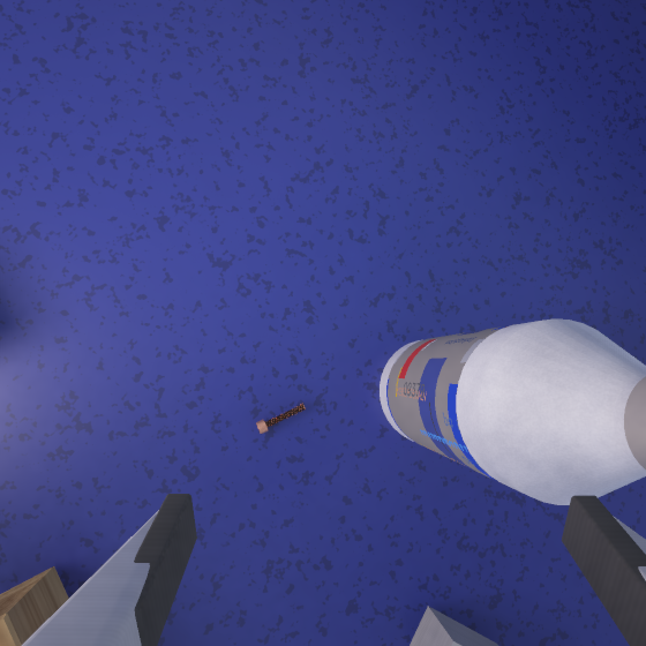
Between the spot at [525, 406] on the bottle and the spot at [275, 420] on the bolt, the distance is 152 mm.
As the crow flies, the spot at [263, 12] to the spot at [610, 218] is 291 mm.
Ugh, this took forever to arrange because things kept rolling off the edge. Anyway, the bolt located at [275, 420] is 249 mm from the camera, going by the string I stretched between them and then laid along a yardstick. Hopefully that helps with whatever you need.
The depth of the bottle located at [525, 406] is 135 mm.
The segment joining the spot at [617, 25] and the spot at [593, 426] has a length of 373 mm.
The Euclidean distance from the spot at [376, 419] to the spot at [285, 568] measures 104 mm.
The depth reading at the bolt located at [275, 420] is 249 mm.
